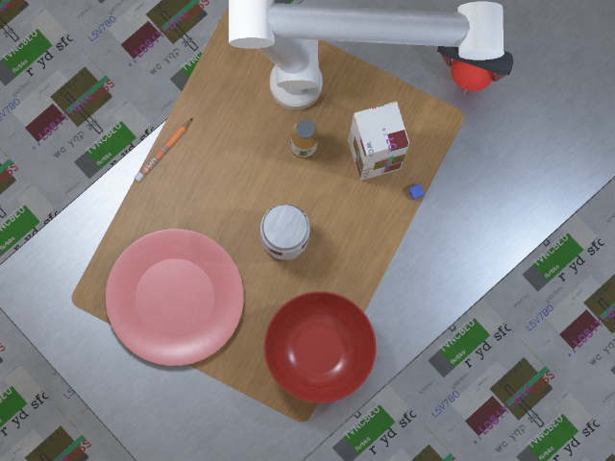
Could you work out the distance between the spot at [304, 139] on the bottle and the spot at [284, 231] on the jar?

0.15 metres.

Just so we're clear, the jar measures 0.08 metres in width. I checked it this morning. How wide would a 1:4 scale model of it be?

0.02 metres.

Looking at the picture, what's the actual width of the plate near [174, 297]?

0.23 metres.

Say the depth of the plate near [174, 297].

3.55 metres.

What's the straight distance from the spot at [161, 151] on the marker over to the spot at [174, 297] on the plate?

0.25 metres.

